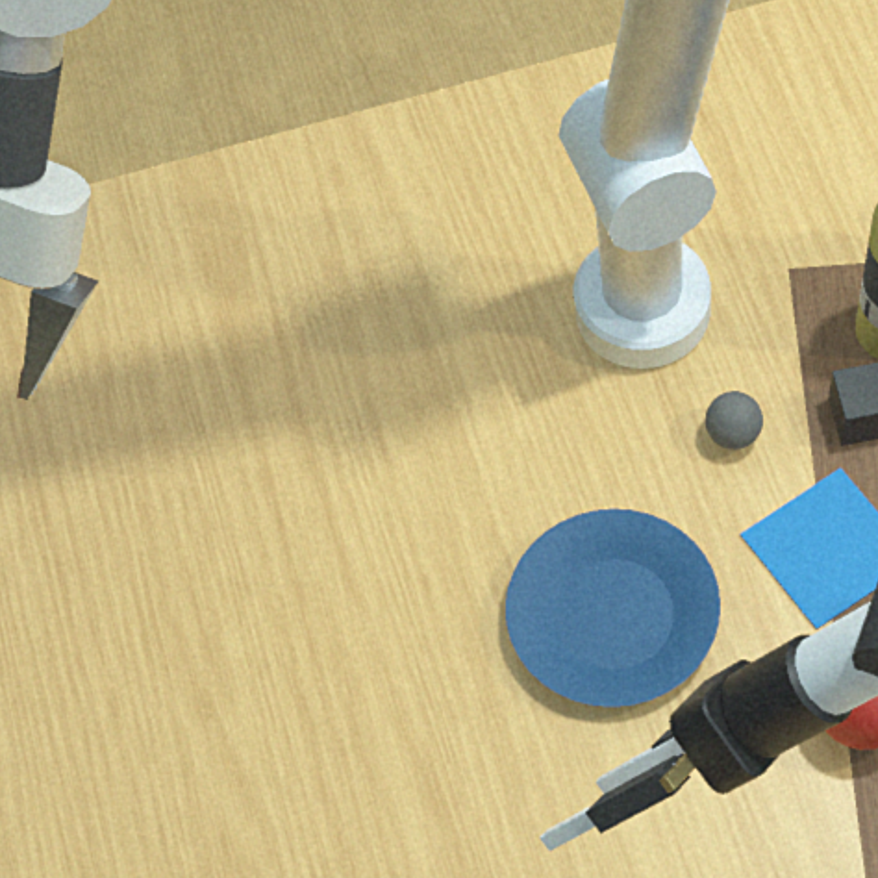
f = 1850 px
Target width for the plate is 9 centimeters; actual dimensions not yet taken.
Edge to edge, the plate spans 15 centimeters.
